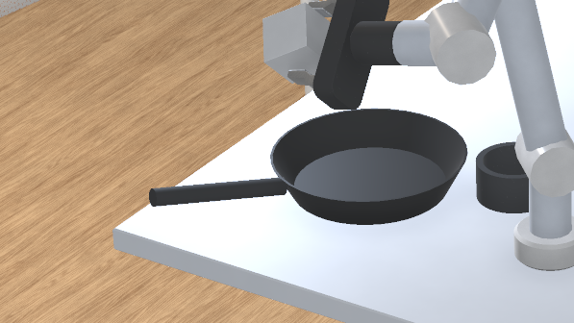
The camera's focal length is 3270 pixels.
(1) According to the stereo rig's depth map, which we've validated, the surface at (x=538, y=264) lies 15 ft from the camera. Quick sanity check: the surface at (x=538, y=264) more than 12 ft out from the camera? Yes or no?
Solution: yes
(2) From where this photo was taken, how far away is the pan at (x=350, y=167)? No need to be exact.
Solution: about 16 ft
